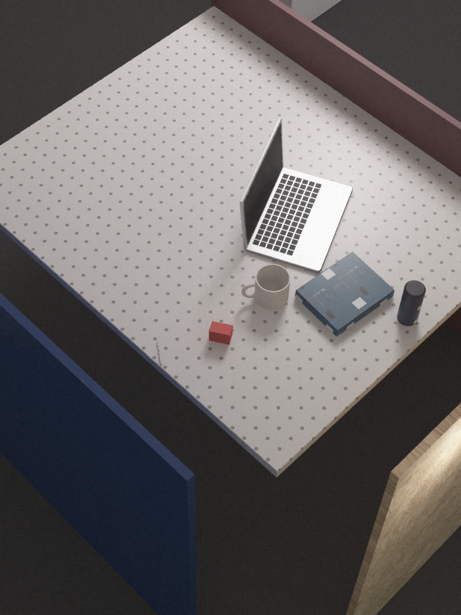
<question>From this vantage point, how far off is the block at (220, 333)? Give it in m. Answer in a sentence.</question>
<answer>I'd estimate 2.76 metres.</answer>
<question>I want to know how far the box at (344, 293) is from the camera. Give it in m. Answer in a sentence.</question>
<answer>The depth is 2.85 metres.</answer>
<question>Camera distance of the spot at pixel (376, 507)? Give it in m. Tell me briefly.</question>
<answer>Somewhere near 3.24 metres.</answer>
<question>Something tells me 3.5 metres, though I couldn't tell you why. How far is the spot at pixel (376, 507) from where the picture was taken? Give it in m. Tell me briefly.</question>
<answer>Around 3.24 metres.</answer>
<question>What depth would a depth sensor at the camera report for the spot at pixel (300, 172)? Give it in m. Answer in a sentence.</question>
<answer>That's 3.1 metres.</answer>
